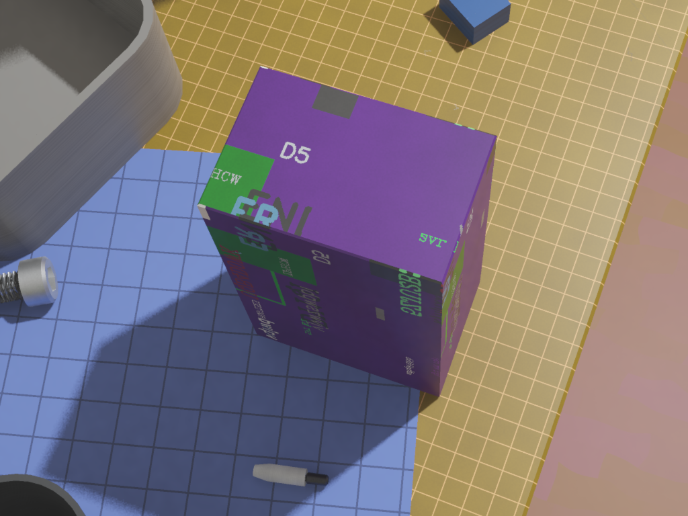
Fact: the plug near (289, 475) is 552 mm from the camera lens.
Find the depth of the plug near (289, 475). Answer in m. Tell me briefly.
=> It's 0.552 m, as stated.
